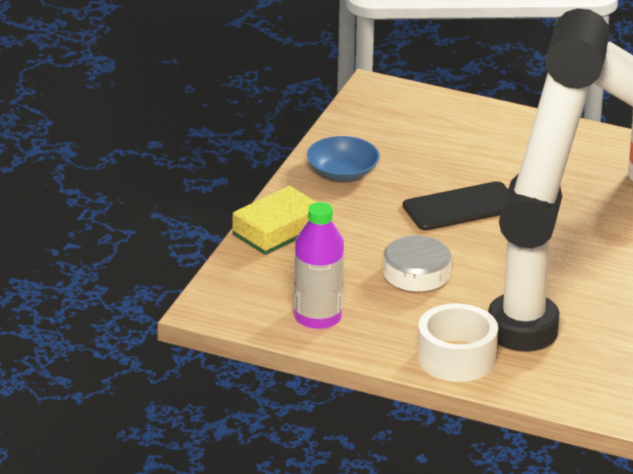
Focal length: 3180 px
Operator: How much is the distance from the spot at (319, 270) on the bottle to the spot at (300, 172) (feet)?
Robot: 1.2
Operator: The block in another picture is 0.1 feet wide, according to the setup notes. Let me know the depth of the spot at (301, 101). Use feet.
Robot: 18.7
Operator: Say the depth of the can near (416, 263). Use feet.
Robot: 13
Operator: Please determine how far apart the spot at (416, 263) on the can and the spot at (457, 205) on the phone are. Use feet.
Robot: 0.6
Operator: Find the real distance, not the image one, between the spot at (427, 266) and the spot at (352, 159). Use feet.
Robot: 1
